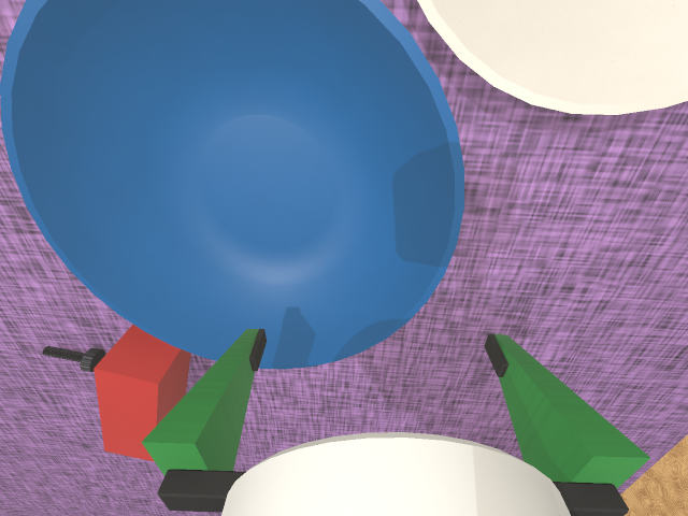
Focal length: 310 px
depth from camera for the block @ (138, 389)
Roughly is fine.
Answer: Somewhere near 16 centimetres.
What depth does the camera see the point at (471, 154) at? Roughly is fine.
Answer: About 13 centimetres.
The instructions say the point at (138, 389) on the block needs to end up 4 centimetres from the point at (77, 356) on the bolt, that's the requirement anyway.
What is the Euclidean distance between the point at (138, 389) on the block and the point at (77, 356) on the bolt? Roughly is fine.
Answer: About 7 centimetres apart.
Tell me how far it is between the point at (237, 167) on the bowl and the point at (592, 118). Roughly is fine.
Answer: Just about 15 centimetres.
